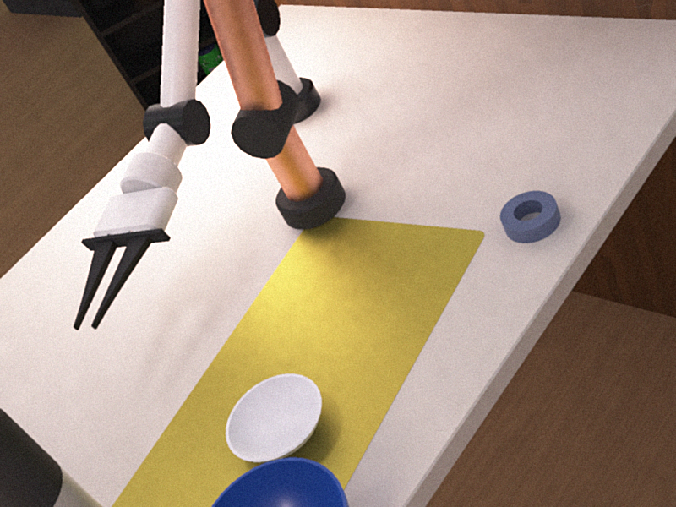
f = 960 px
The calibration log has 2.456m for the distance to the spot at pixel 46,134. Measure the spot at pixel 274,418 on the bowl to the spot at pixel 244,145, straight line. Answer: 0.253m
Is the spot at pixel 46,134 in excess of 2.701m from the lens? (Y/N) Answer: N.
